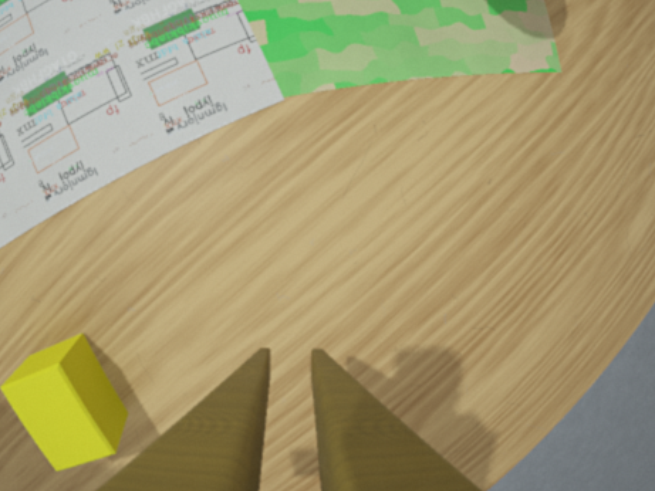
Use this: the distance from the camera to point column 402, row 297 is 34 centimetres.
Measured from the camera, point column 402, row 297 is 34 centimetres away.
